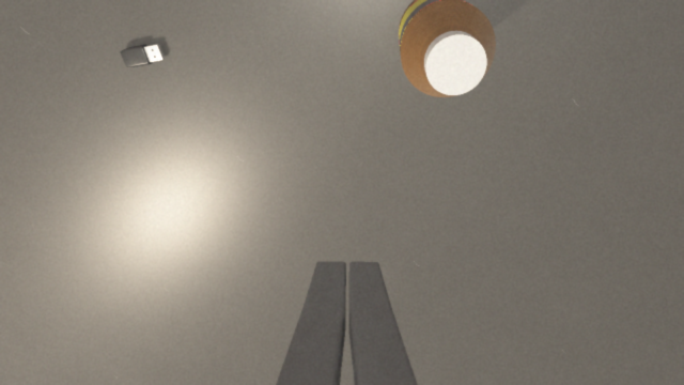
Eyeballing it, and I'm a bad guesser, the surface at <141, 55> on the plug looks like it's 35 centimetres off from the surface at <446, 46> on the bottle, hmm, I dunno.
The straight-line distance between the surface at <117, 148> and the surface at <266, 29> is 19.1 centimetres.
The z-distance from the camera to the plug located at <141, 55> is 33.7 centimetres.
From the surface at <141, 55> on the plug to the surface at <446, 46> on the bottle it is 25.7 centimetres.
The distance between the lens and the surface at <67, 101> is 37.5 centimetres.
